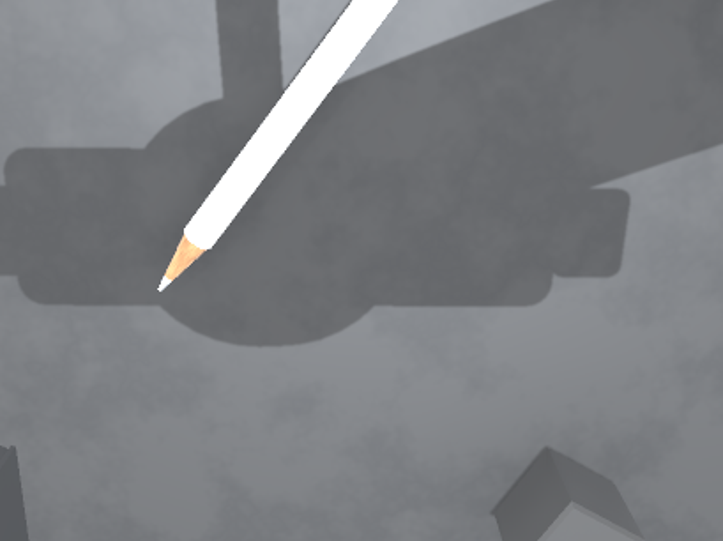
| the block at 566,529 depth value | 0.22 meters |
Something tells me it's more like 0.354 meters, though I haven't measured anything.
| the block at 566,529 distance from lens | 0.22 meters |
